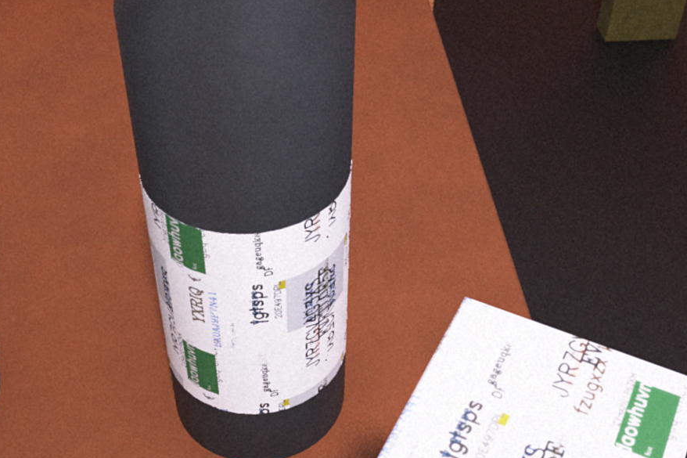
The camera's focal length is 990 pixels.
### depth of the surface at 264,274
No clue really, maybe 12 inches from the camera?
Approximately 15.7 inches.

